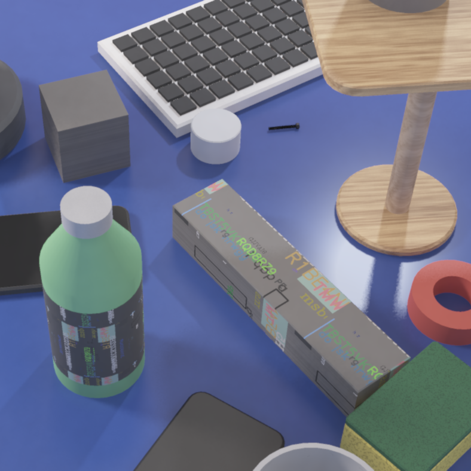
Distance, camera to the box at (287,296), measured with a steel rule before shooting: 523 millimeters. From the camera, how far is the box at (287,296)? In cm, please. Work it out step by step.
Depth = 52.3 cm (given)
No estimate is needed, so the answer is 52.3 cm.
